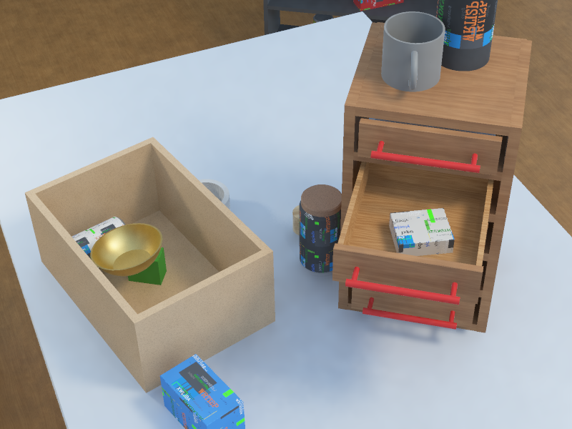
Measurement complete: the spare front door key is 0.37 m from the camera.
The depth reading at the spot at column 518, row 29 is 3.84 m.
